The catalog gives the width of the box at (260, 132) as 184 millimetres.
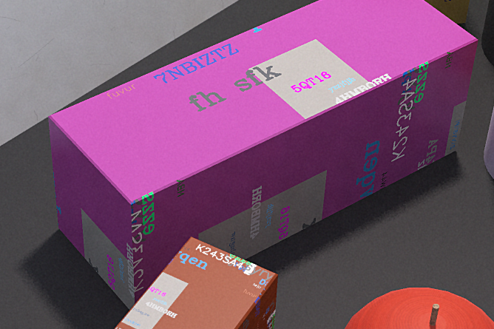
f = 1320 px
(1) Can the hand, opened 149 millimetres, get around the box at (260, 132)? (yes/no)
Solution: No.
